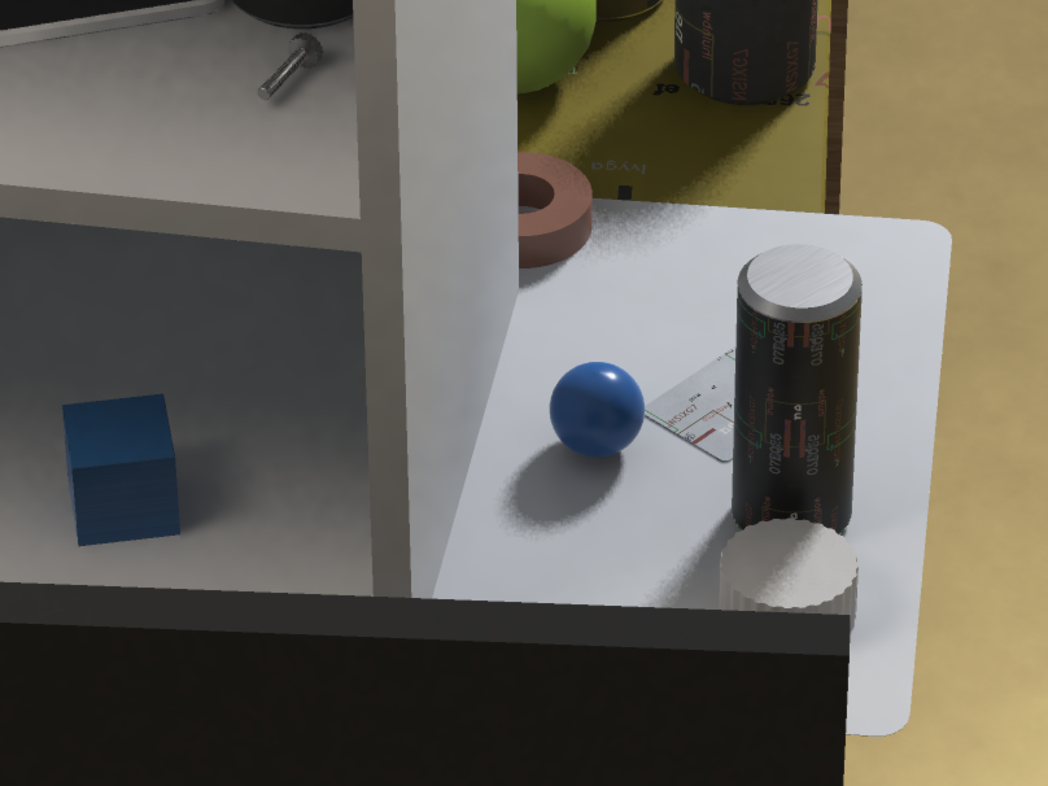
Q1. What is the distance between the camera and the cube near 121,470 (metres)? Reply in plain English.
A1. I'd estimate 2.07 m.

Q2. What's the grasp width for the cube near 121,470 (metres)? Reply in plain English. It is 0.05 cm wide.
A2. It looks closer to 0.05 m, so I'd double-check that 0.05 cm.

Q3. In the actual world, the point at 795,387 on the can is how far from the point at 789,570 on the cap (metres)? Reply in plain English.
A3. The distance is about 0.08 m.

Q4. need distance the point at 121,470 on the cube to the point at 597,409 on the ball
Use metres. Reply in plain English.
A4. Around 0.22 m.

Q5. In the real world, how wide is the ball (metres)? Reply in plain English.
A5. Approximately 0.04 m.

